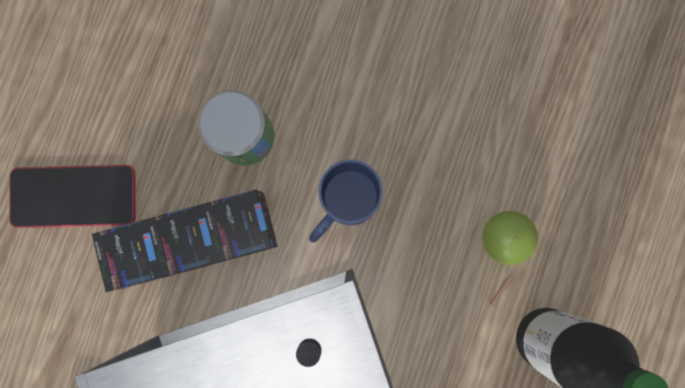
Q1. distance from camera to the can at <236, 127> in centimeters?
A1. 77.6 cm.

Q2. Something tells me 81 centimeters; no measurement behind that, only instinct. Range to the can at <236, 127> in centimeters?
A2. Roughly 77.6 cm from the viewpoint.

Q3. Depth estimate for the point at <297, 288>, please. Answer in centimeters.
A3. 86.5 cm or so.

